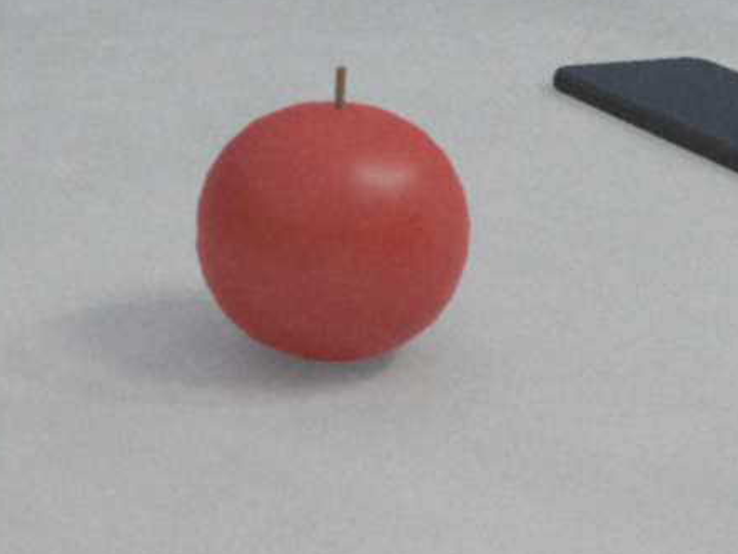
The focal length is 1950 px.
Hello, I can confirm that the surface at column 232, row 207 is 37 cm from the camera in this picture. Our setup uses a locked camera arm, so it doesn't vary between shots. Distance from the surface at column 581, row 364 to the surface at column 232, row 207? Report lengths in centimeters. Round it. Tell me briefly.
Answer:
Straight line: 8 cm.
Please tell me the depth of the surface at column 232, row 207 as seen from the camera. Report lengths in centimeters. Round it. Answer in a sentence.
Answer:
The camera is 37 cm from the surface at column 232, row 207.
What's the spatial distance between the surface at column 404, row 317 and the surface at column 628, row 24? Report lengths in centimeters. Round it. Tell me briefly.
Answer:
Straight line: 37 cm.
